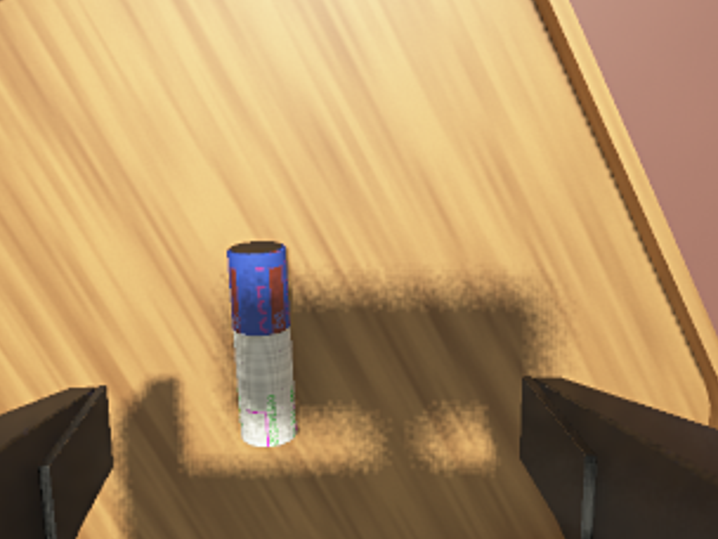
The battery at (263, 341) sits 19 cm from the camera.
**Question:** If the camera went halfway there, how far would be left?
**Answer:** 9.5 cm

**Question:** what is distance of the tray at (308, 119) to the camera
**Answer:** 19.1 cm

